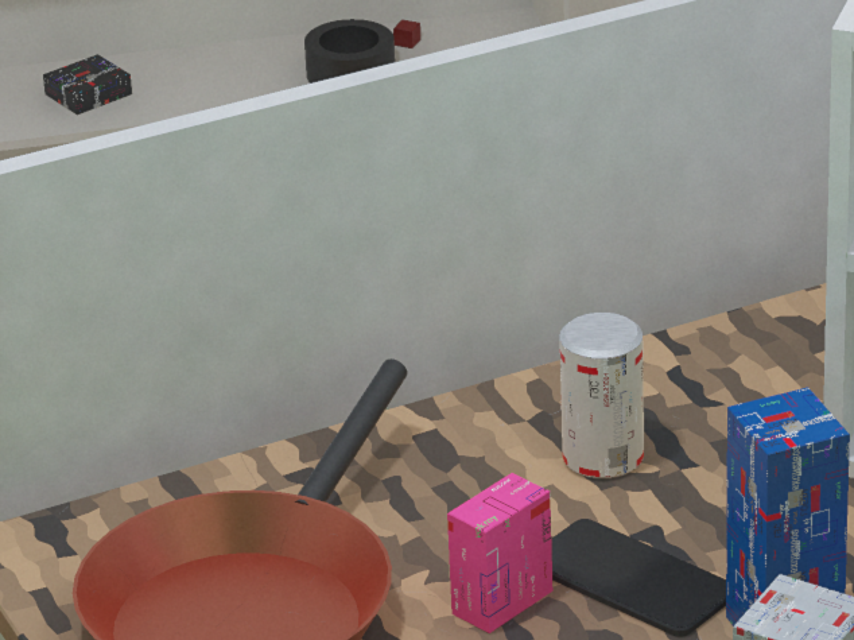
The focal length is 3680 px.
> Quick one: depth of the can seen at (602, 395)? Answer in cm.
291 centimeters.
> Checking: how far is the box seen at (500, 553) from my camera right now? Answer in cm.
276 centimeters.
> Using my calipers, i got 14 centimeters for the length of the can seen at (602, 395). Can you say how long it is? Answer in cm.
14 centimeters.
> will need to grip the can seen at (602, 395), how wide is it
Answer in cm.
7 centimeters.
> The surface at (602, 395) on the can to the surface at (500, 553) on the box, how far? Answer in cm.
22 centimeters.
